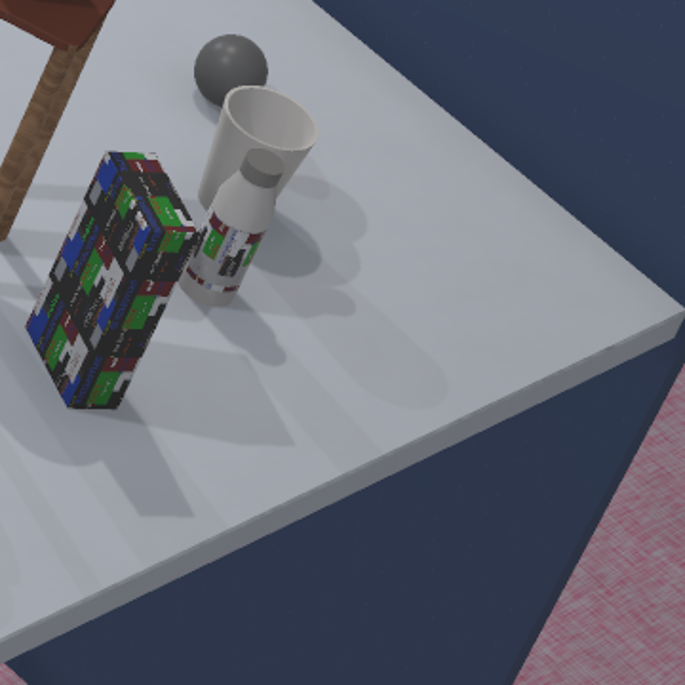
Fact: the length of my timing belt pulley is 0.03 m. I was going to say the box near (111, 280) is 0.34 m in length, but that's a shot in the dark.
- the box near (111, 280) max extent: 0.18 m
